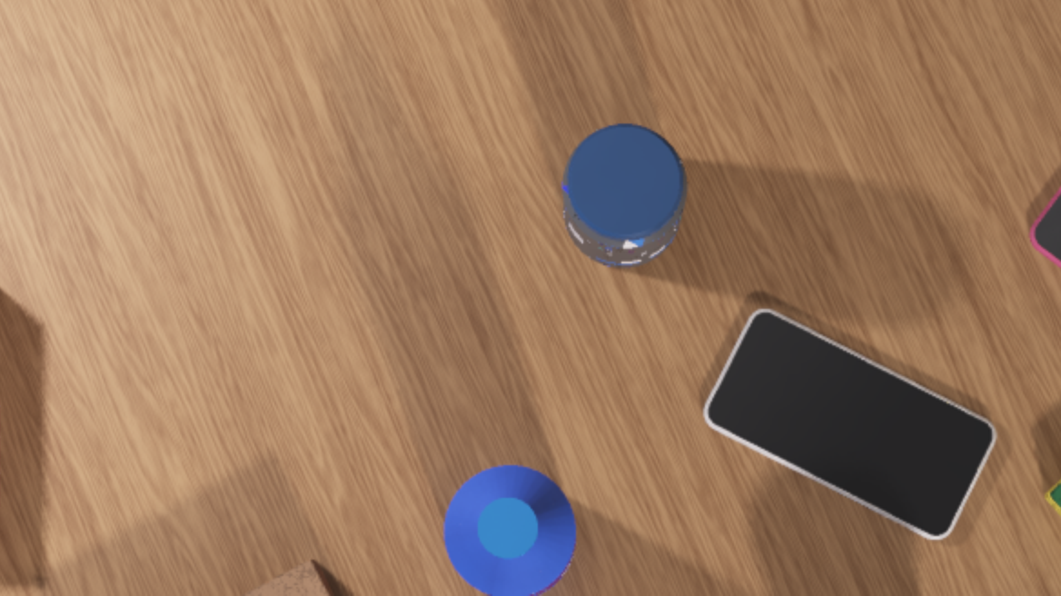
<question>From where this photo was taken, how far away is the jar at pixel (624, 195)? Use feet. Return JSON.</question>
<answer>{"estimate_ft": 5.4}</answer>
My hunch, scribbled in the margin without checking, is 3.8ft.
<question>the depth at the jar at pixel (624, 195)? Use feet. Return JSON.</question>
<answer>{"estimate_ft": 5.4}</answer>
